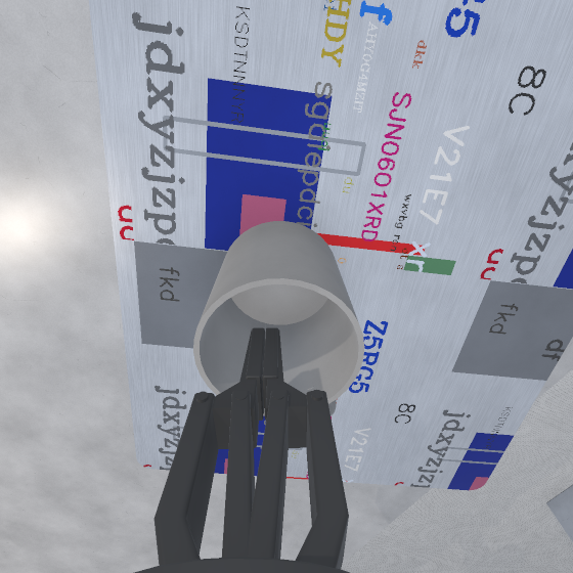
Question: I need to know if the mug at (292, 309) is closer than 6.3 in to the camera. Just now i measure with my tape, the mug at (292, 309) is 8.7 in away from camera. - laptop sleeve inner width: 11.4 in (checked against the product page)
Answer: No

